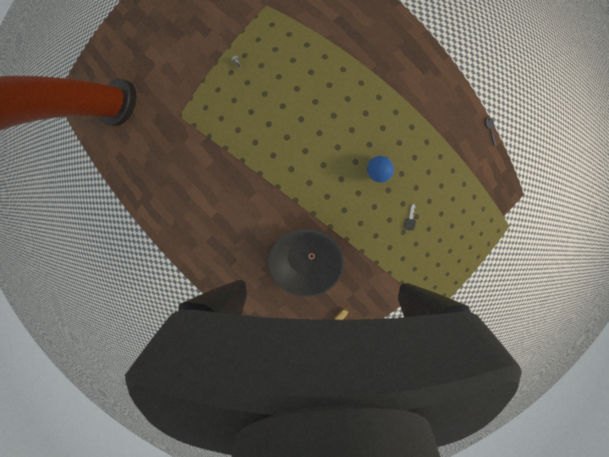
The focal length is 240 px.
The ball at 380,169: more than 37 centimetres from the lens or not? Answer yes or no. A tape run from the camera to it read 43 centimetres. Yes
